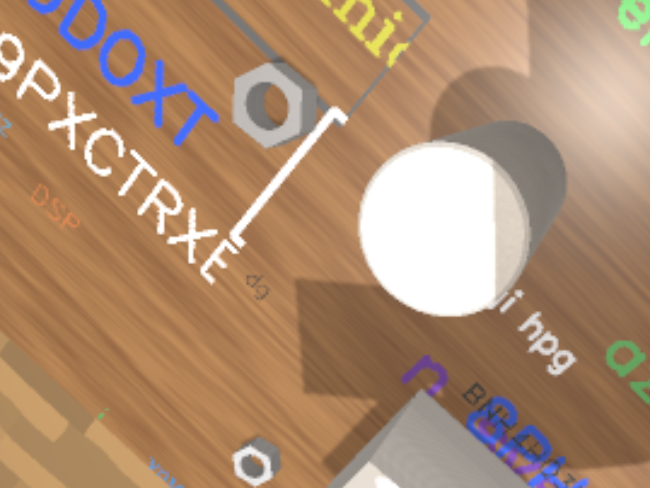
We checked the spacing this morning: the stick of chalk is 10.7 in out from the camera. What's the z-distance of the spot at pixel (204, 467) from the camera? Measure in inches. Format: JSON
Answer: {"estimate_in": 10.2}
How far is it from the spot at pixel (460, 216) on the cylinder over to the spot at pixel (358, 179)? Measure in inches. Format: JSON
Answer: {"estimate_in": 3.3}
